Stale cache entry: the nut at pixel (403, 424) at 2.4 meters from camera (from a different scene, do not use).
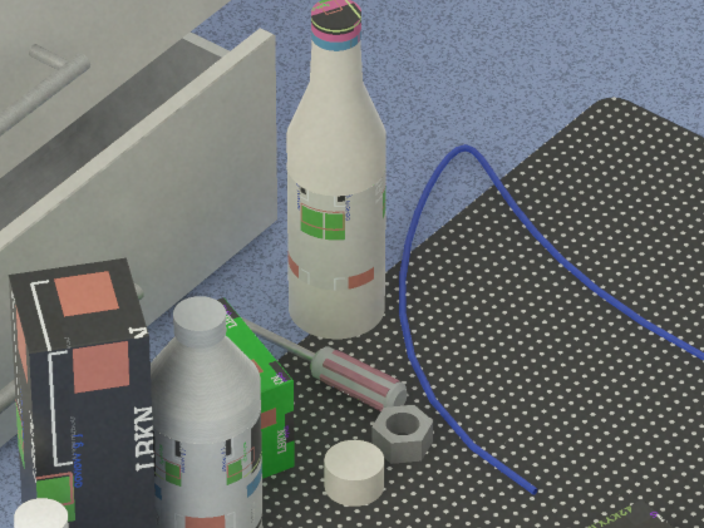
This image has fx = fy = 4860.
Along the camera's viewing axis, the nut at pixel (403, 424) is 2.9 meters out.
